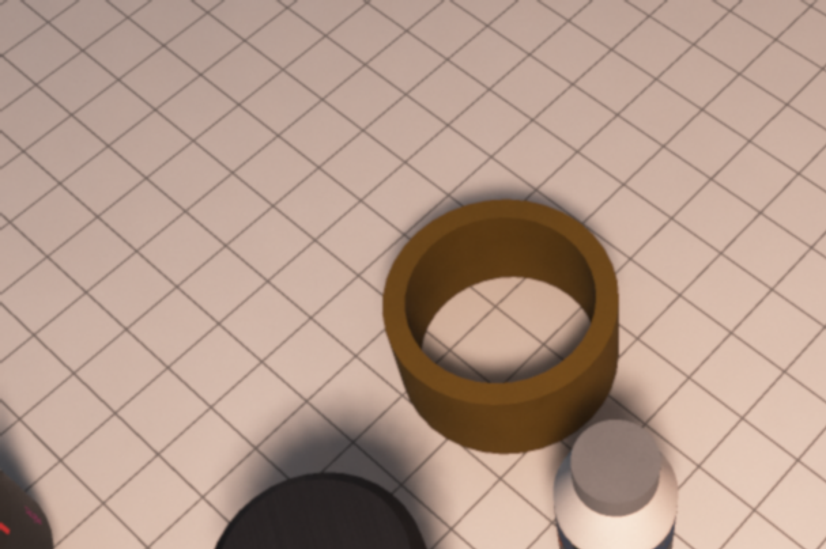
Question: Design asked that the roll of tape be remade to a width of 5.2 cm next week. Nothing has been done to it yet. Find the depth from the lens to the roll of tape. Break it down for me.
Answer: True size ≈ 9.1 cm
Edge pixels: (385, 326), (618, 326)
Apparent size = 618 - 385 = 233 px
Focal length ≈ 1270 px
Distance = focal length * true size / apparent size = 1270 * 9.1 / 233 = 49.6 cm
